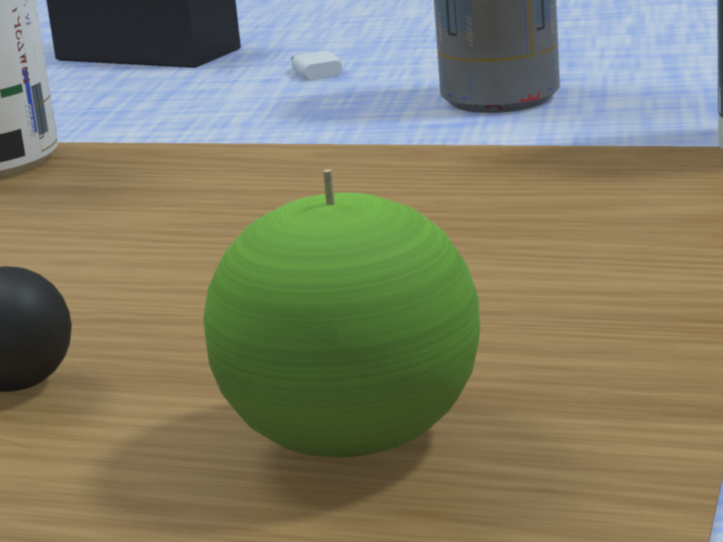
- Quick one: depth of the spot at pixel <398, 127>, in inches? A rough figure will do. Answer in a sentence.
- The camera sees the spot at pixel <398, 127> at a depth of 33 inches.
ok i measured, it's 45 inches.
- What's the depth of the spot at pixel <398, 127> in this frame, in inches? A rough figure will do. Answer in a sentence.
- The z-distance from the camera to the spot at pixel <398, 127> is 45 inches.
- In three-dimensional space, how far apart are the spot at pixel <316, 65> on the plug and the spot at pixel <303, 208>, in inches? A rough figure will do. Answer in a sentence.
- The spot at pixel <316, 65> on the plug and the spot at pixel <303, 208> are 26 inches apart.
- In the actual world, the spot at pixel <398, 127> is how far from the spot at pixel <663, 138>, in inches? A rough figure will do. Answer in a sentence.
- A string stretched from the spot at pixel <398, 127> to the spot at pixel <663, 138> would measure 8 inches.
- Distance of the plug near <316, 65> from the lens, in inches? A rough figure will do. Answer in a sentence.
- The camera sees the plug near <316, 65> at a depth of 51 inches.
